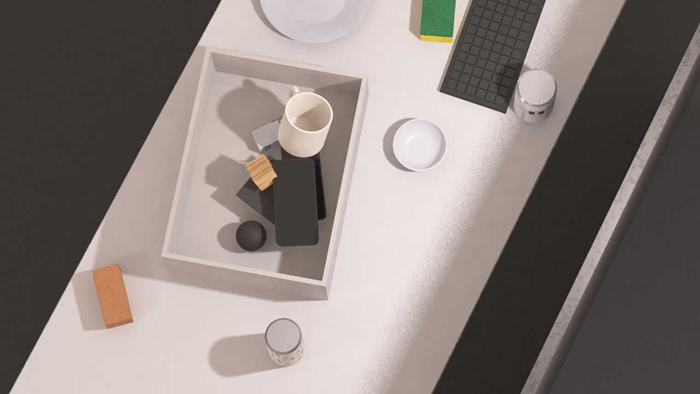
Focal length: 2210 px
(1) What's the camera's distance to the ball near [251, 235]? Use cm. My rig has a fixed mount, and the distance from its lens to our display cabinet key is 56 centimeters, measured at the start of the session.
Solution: 401
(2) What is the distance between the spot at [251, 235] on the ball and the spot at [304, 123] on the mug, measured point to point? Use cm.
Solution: 23
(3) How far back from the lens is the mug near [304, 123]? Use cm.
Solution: 406
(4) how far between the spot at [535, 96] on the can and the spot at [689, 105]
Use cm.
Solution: 106
